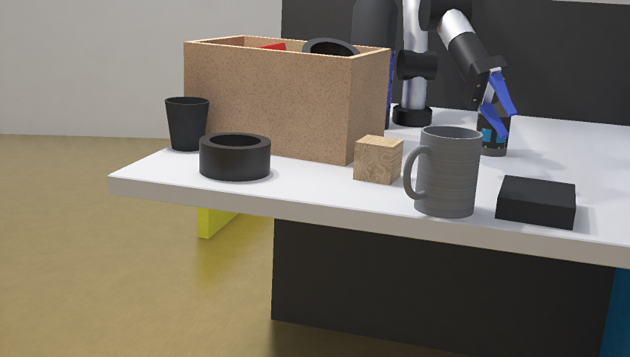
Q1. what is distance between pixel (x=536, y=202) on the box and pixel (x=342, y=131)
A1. 333 mm.

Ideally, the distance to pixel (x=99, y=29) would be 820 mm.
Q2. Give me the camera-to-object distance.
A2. 3675 mm.

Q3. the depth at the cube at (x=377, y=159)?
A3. 988 mm.

